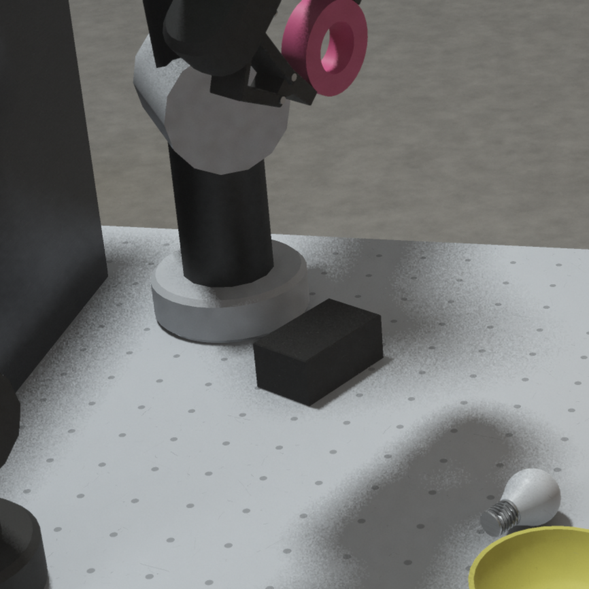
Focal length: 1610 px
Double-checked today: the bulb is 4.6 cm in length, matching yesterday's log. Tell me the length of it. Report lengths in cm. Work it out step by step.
Physical size = 4.6 cm, as given
Answer: 4.6 cm
